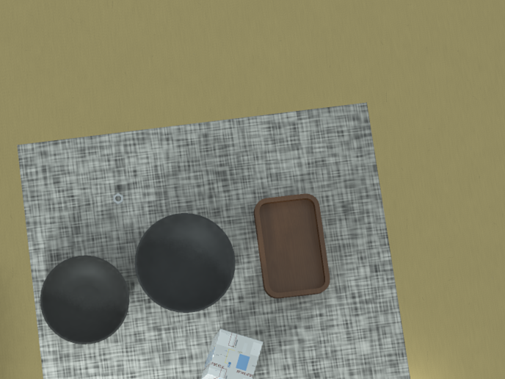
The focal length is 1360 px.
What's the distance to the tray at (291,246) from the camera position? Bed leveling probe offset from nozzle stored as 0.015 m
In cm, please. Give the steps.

True size ≈ 11.3 cm
Edges: (258, 250), (324, 241)
Size in the image = √((324 − 258)² + (250 − 241)²) = 67 px
Depth = focal length × true size / size in the image = 1360 × 11.3 / 67 = 229.4 cm
